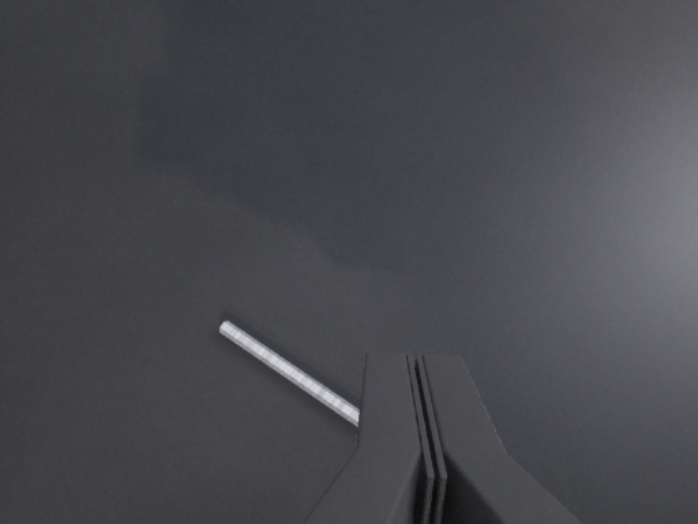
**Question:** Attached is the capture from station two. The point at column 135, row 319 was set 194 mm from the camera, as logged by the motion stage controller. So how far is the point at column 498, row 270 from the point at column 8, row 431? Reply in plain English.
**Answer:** The Euclidean distance from the point at column 498, row 270 to the point at column 8, row 431 measures 170 mm.

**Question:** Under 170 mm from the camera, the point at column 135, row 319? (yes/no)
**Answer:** no

